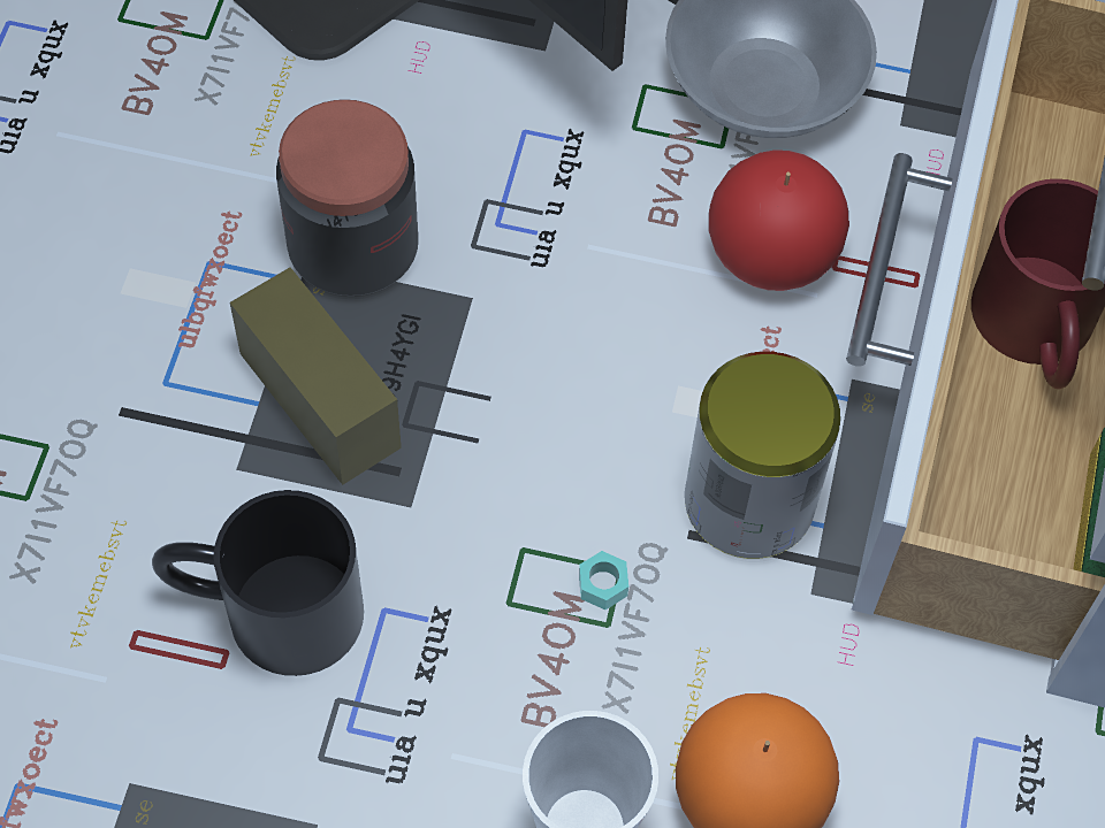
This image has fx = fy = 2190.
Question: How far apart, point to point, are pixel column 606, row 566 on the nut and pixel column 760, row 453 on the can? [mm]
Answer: 128 millimeters

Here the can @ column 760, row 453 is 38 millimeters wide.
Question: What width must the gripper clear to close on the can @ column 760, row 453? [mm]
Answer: 38 millimeters

